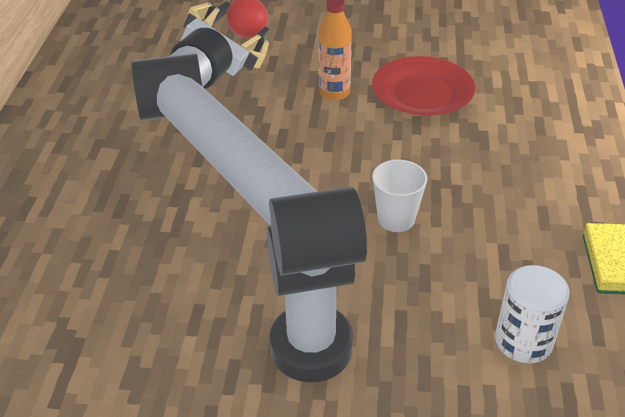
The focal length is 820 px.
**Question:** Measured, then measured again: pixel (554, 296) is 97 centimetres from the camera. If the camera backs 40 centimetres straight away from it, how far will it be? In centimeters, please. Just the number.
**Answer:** 137

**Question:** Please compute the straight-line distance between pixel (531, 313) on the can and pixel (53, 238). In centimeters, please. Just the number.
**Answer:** 69

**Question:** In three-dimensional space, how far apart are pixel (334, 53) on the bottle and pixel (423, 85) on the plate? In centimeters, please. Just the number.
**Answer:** 19

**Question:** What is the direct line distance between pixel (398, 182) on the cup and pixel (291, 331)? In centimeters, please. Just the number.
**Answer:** 32.8

